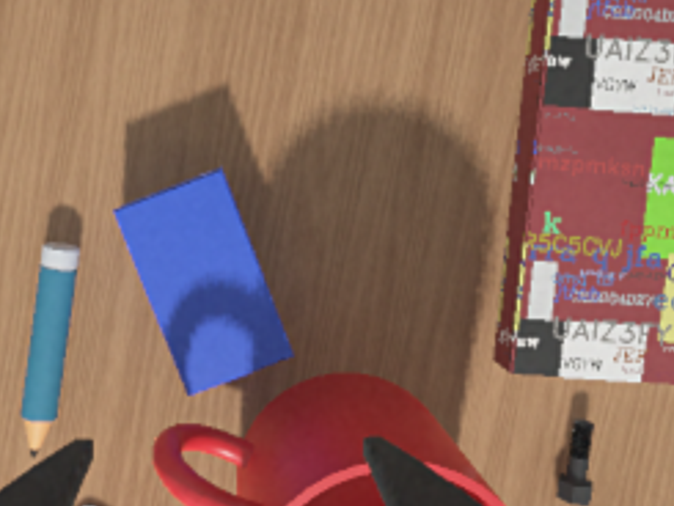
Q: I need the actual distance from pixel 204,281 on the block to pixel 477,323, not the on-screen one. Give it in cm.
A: 11.4 centimetres.
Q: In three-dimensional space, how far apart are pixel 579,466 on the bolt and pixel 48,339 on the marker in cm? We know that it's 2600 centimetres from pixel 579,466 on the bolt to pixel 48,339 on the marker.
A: Roughly 21.5 centimetres. The 2600 centimetres figure must have the wrong number or unit.
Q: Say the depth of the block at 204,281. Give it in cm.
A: 28.9 centimetres.
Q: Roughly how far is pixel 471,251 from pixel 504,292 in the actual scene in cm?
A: 2 centimetres.
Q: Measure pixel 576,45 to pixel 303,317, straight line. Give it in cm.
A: 14.3 centimetres.
